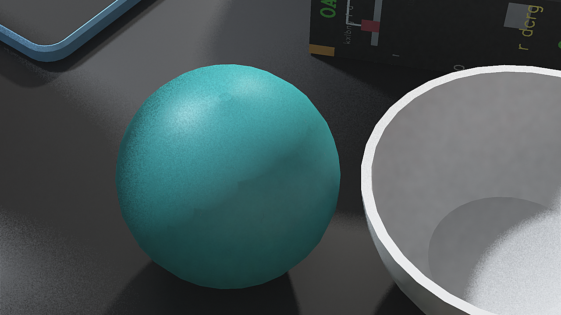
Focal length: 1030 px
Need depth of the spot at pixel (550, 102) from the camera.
The spot at pixel (550, 102) sits about 33.1 centimetres away.

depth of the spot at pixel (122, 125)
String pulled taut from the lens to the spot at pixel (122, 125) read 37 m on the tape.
About 36.6 centimetres, going by the photo. Is 37 m a typo?

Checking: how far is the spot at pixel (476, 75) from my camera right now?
Around 32.5 centimetres.

